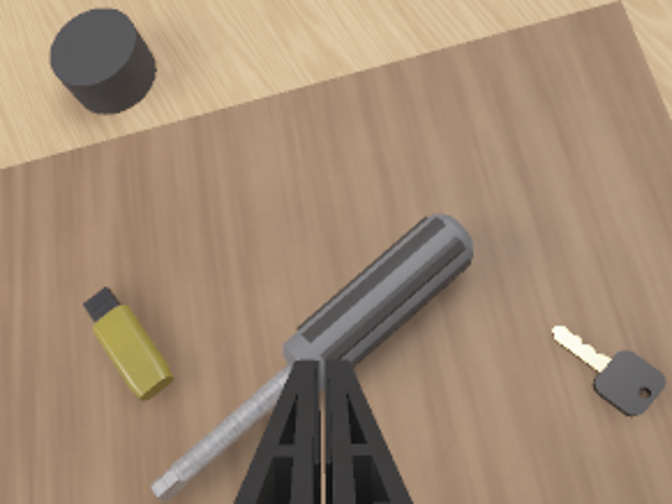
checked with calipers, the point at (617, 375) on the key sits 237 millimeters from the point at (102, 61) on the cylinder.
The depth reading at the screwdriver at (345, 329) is 199 millimeters.
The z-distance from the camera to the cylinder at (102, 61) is 268 millimeters.
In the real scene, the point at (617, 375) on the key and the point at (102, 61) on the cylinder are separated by 237 millimeters, point to point.
